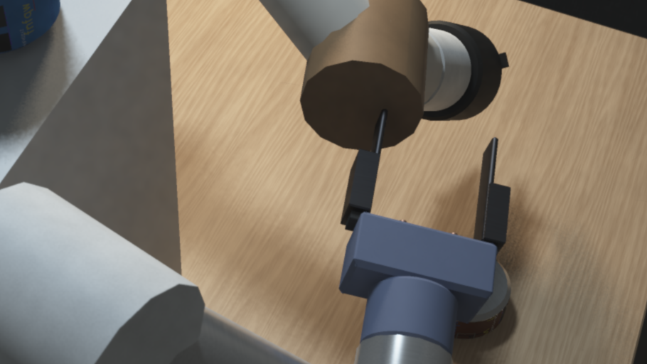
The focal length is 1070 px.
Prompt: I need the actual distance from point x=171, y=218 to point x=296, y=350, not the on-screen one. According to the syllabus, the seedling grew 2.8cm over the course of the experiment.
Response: About 17.3cm.

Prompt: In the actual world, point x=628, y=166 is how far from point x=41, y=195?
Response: About 78.9cm.

